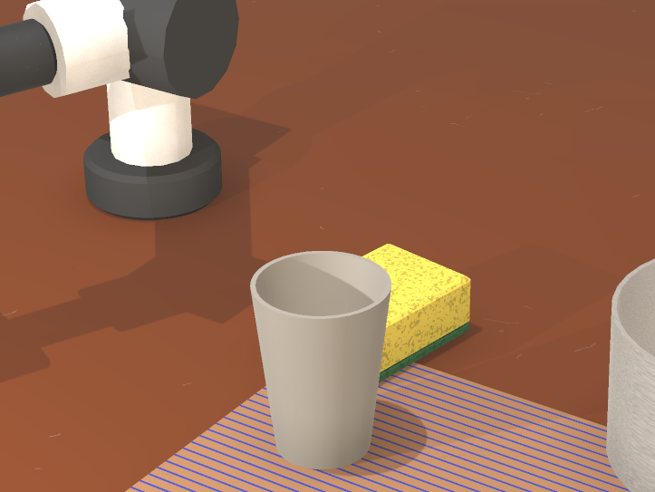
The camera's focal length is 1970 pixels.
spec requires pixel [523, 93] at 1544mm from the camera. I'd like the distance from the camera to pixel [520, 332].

1285mm.

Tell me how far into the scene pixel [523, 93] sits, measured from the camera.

1633mm.

